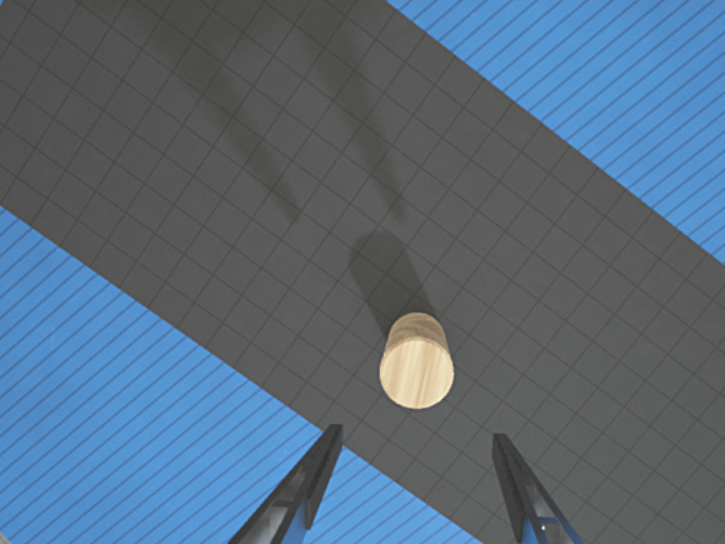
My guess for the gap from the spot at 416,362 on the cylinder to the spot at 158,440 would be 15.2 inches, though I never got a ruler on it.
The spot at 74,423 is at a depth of 10.8 inches.
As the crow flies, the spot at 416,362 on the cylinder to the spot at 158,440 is 7.3 inches.
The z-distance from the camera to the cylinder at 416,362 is 7 inches.
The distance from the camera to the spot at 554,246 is 8.7 inches.
